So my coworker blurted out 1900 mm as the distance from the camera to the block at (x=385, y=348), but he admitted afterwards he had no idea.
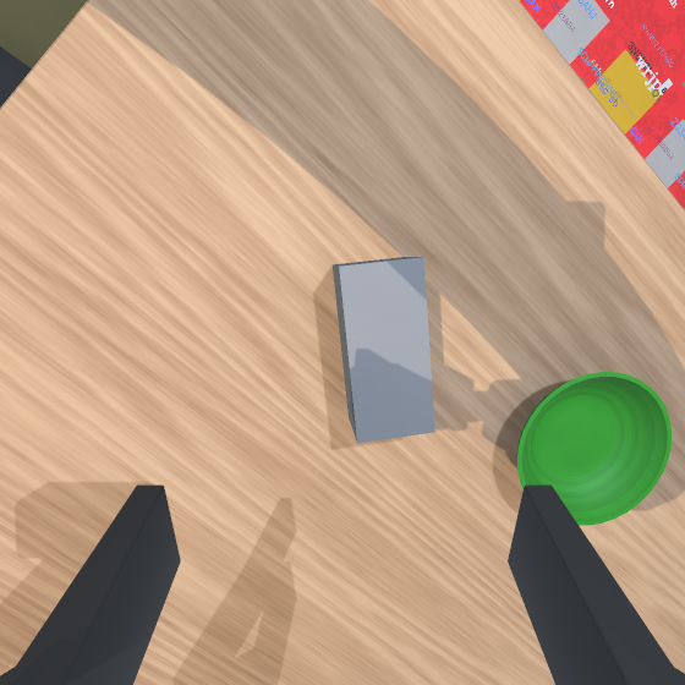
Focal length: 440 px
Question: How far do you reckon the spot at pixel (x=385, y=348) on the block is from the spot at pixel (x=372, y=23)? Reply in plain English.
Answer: Estimated: 178 mm.

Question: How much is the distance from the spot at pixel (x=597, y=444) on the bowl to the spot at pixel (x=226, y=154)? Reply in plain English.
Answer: It's about 303 mm.

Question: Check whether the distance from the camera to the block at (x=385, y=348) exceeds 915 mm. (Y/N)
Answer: N

